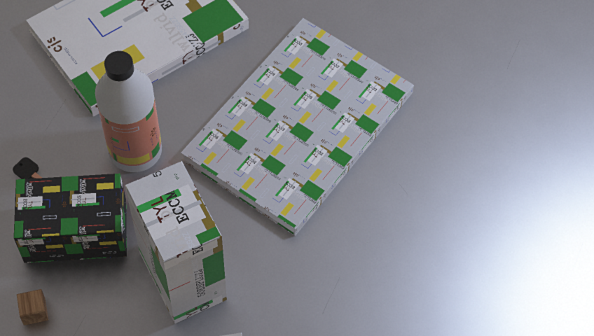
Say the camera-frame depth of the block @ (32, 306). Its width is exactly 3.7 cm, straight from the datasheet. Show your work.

Physical size ≈ 3.7 cm (given)
Edges: (19, 309), (45, 304)
Size in the image = √((45 − 19)² + (309 − 304)²) = 26 px
Focal length ≈ 1210 px
Distance from the camera = focal length × physical size / size in the image = 1210 × 3.7 / 26 = 172.2 cm
